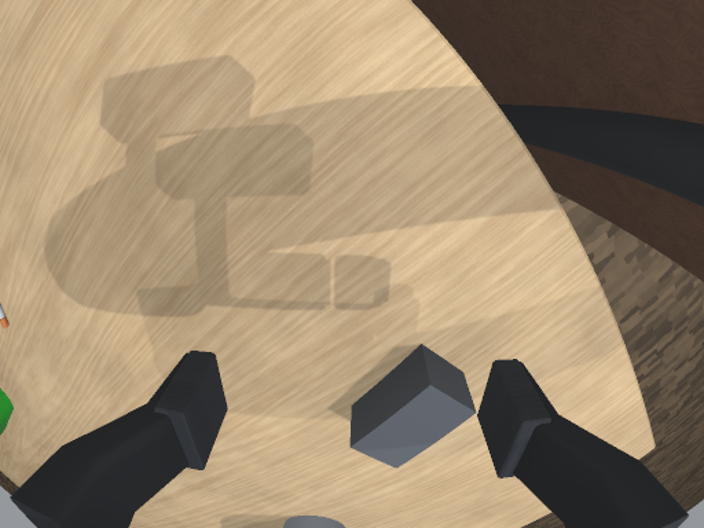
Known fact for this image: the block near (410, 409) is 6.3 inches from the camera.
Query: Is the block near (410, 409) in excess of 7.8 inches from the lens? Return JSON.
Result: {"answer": false}
